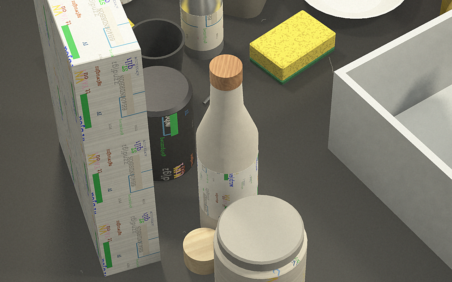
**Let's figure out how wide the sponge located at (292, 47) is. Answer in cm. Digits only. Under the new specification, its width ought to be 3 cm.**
6.2

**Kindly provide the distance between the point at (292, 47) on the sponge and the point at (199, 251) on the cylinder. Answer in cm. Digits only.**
30.6

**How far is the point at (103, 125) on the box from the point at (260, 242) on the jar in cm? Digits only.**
18.4

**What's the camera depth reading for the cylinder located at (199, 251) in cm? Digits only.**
116.1

